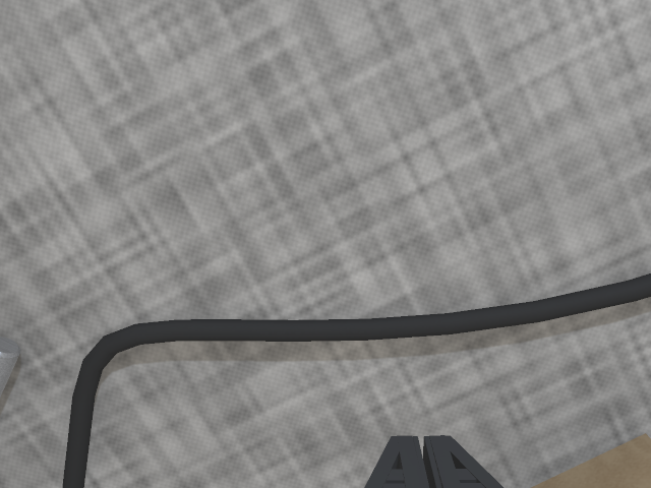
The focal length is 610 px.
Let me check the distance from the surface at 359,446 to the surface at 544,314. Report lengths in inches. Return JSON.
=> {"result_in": 2.5}
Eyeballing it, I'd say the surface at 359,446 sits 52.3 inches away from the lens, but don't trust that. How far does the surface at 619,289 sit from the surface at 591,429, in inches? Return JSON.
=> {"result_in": 1.7}
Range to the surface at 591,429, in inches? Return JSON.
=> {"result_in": 6.6}
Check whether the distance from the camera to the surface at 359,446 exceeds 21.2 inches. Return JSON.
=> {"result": false}
